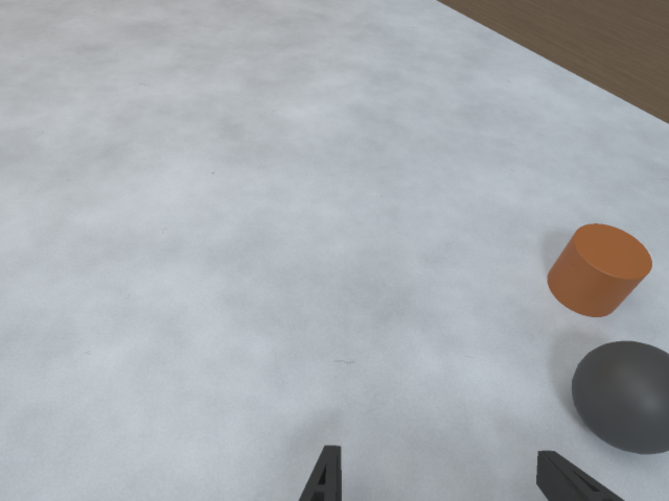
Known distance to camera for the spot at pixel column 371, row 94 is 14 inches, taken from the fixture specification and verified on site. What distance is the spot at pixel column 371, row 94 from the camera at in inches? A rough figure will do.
14 inches

